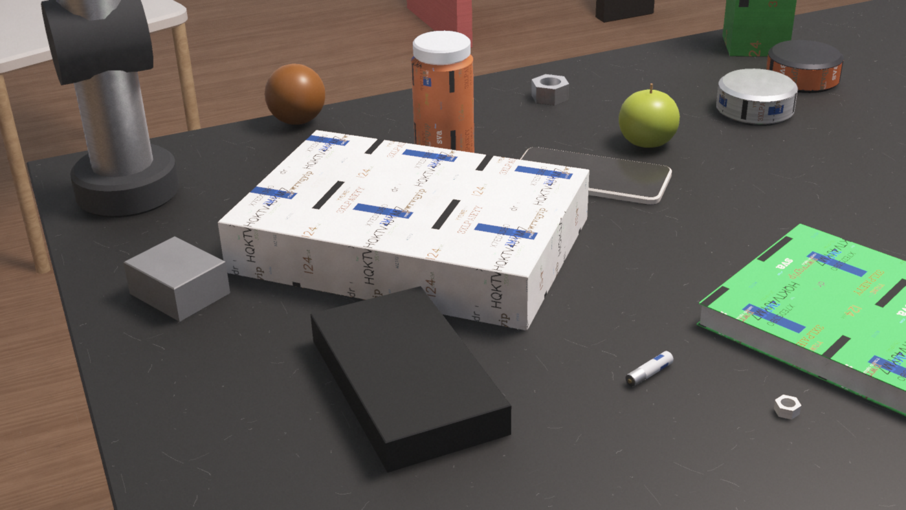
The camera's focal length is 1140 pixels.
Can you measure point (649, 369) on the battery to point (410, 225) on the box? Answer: roughly 24.1 cm
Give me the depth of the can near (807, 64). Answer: roughly 130 cm
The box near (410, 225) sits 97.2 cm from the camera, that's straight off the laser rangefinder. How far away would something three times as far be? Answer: 291.6 cm
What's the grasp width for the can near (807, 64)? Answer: roughly 8.4 cm
